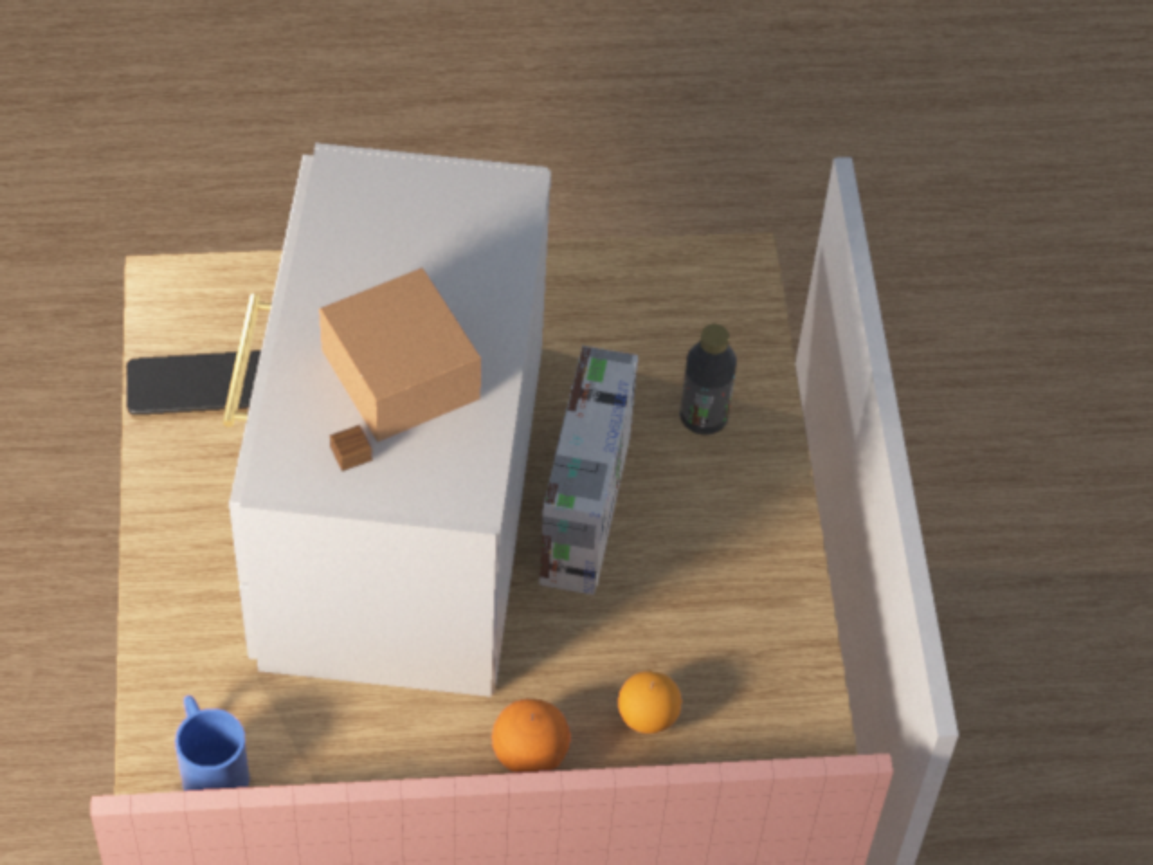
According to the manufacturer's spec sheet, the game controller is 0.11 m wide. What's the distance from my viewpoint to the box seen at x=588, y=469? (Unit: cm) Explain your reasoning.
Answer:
True size ≈ 25.3 cm
Edges: (561, 589), (613, 351)
Apparent size = √((613 − 561)² + (589 − 351)²) = 244 px
Focal length ≈ 2610 px
Depth = focal length × true size / apparent size = 2610 × 25.3 / 244 = 270.6 cm
